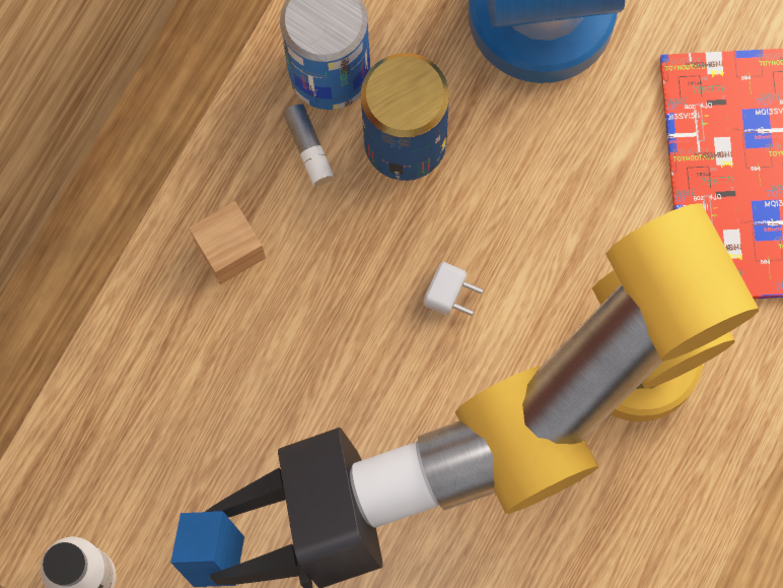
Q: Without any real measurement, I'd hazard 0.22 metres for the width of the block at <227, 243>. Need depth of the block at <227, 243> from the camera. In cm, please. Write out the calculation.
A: True span ≈ 4.2 cm
Edge pixels: (204, 256), (251, 228)
Apparent span = √((251 − 204)² + (256 − 228)²) = 55 px
Focal length ≈ 2020 px
Depth = focal length × true span ÷ apparent span = 2020 × 4.2 ÷ 55 = 154.3 cm
